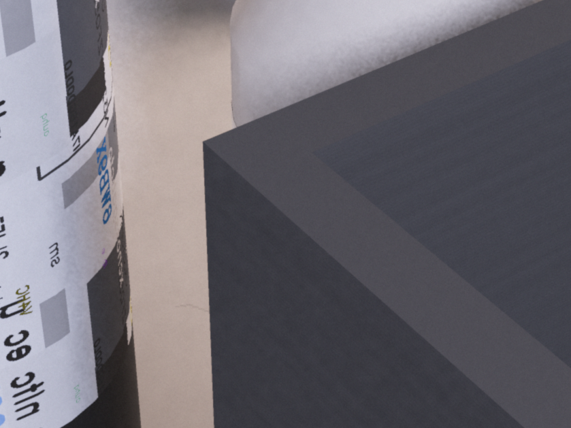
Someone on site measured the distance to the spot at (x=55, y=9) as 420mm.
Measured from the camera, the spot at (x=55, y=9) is 420mm away.
